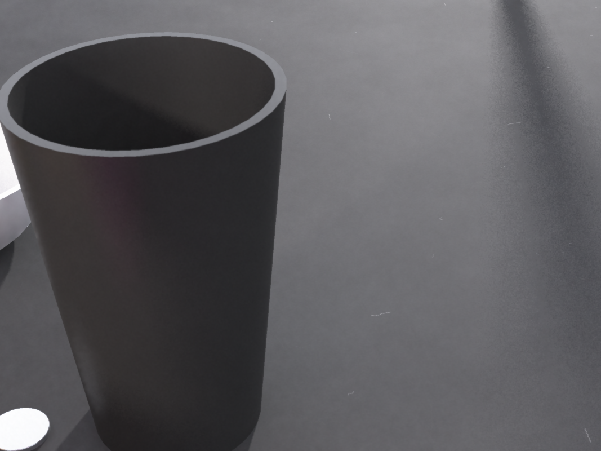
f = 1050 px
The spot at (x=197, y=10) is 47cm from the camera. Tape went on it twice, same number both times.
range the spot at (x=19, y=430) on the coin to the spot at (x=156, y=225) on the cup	8cm
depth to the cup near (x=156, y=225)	19cm
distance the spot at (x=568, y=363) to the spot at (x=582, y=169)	10cm
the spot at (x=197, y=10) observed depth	47cm
